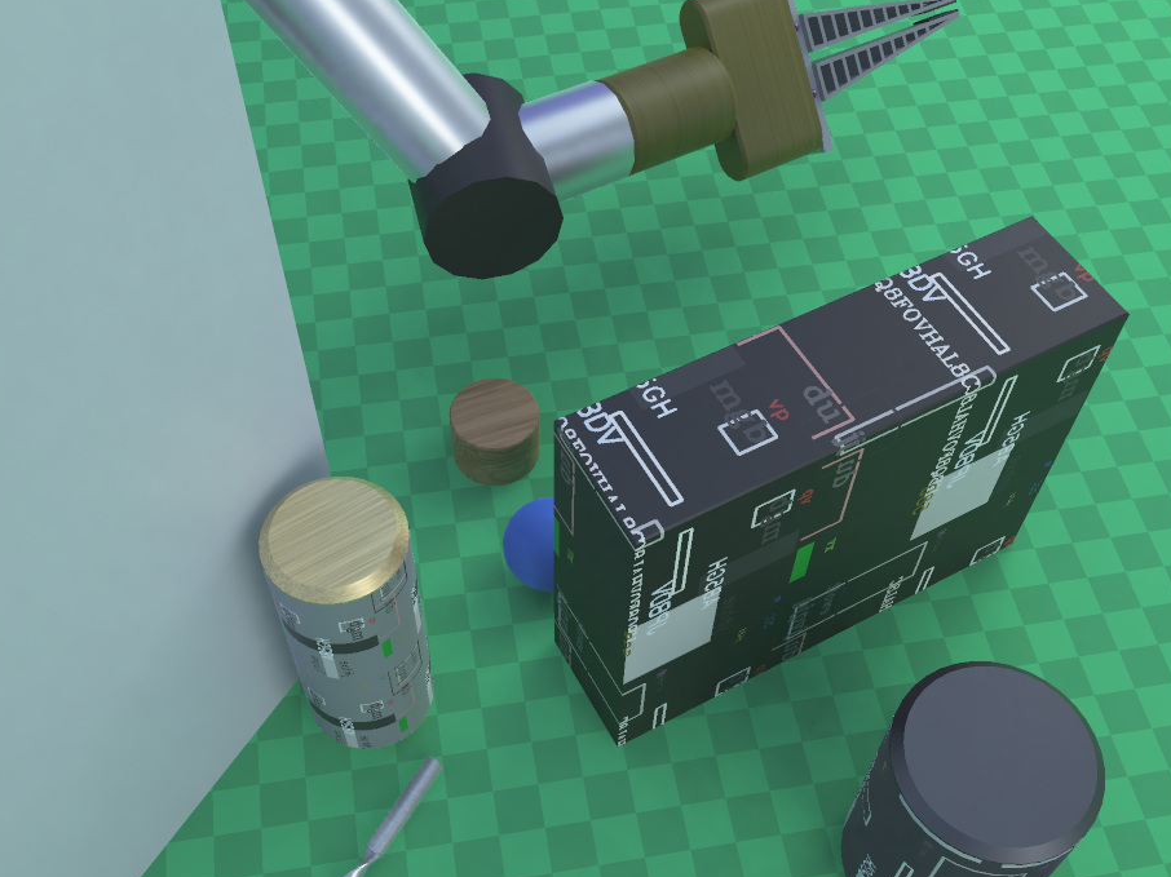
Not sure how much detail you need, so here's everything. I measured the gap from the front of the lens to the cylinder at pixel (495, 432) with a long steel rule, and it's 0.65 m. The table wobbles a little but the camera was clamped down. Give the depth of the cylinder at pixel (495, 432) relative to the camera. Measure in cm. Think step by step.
Distance from the camera = 65.0 cm, as given
Answer: 65.0 cm
